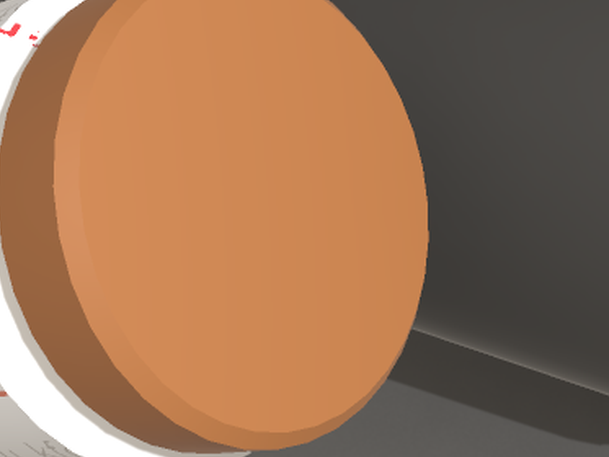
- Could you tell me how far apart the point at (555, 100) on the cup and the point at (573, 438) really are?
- Estimated: 8 cm.
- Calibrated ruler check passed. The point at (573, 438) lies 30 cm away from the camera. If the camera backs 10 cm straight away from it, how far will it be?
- That comes to 40 cm.
